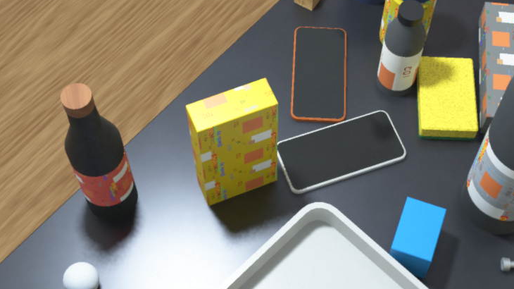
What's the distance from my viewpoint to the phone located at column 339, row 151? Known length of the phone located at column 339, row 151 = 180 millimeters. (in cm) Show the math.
Real size ≈ 18.0 cm (your figure)
Opposite edges: (283, 169), (397, 132)
Apparent size = √((397 − 283)² + (169 − 132)²) = 120 px
Focal length ≈ 880 px
Distance = focal length × real size / apparent size = 880 × 18.0 / 120 = 132.0 cm
